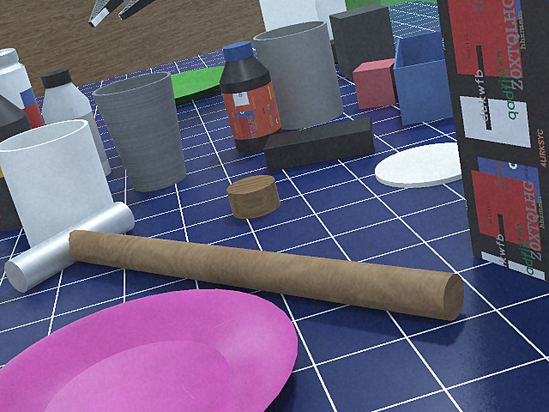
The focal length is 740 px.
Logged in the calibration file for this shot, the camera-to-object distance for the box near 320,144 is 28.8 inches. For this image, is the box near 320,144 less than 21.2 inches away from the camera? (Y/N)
N.
